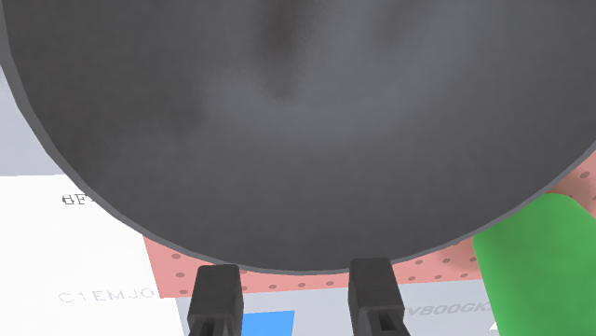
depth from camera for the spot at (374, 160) 17 cm.
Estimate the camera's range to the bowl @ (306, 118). 16.5 cm.
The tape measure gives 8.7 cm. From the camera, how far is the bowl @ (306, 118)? 8.7 cm.
